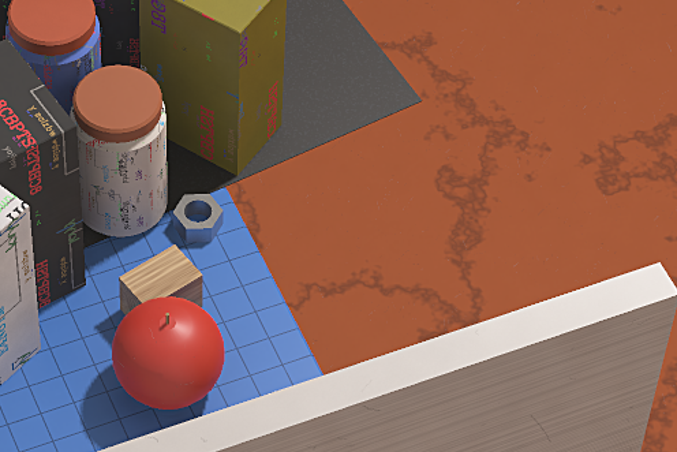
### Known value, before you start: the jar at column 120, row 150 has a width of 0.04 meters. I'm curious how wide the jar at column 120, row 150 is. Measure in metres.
The answer is 0.04 meters.

